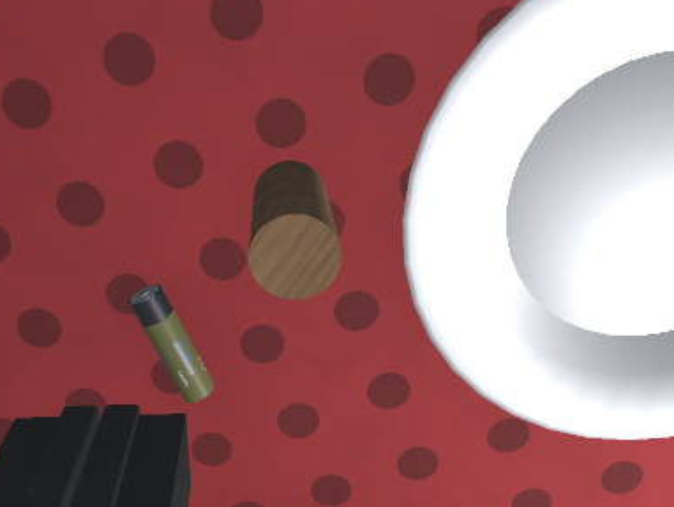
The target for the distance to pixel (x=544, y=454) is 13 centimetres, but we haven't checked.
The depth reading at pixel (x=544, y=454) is 40 centimetres.
